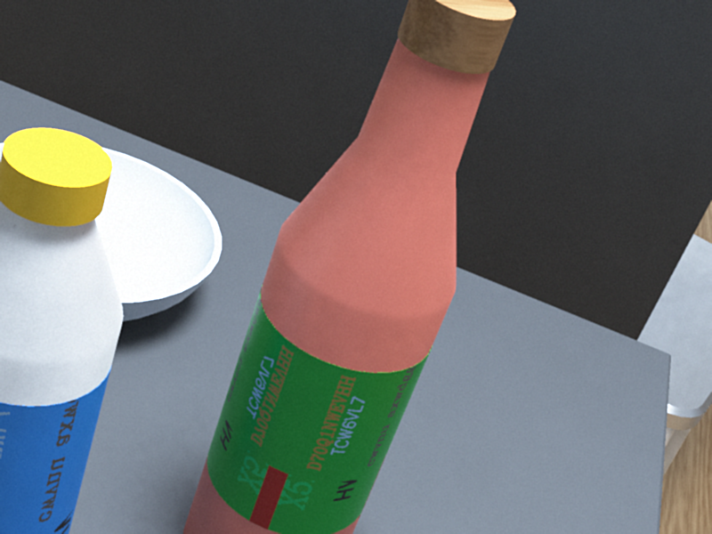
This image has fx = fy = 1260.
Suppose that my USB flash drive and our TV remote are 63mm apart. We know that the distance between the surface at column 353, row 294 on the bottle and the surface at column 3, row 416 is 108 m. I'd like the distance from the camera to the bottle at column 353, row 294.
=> 382mm
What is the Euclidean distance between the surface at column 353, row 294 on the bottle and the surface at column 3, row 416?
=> 108 m can't be right. It looks like about 108mm.
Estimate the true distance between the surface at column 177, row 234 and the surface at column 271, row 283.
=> 217mm
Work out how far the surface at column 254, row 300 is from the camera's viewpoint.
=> 614mm
